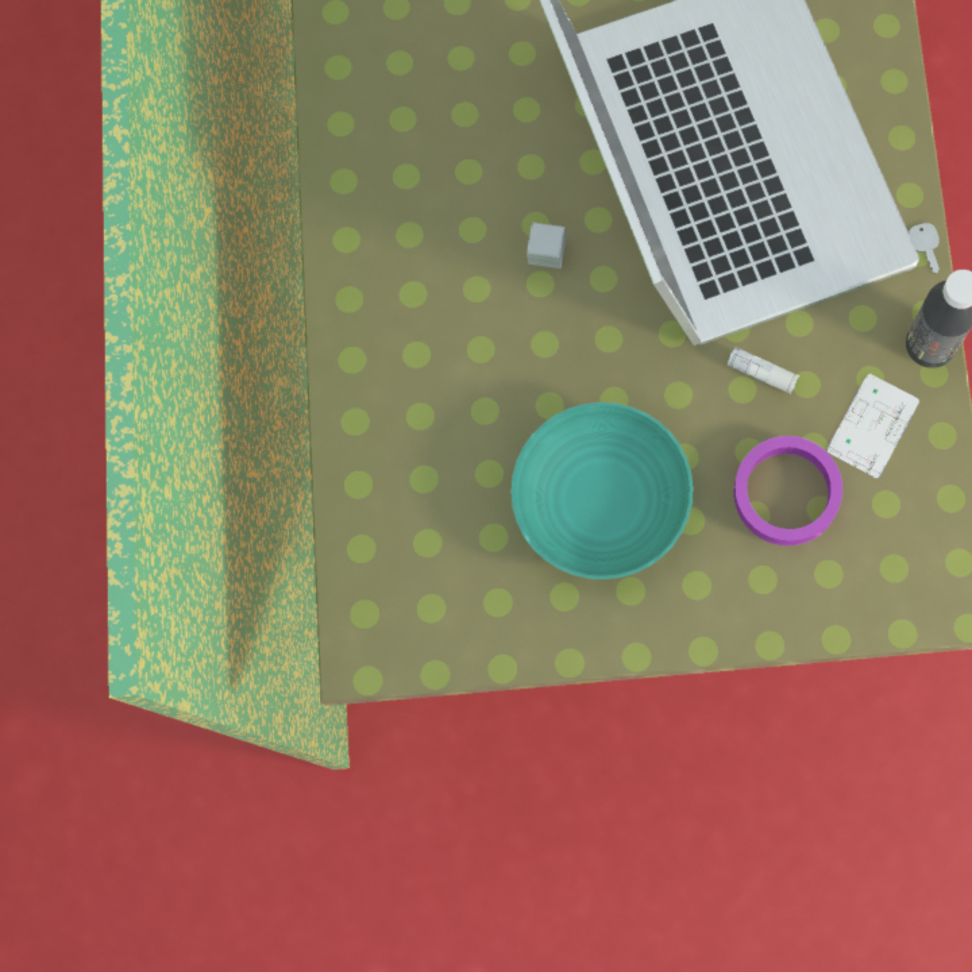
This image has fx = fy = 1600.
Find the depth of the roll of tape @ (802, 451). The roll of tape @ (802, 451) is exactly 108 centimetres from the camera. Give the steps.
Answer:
Distance = 108.0 cm (as stated)
No estimate is needed, so the answer is 108.0 cm.
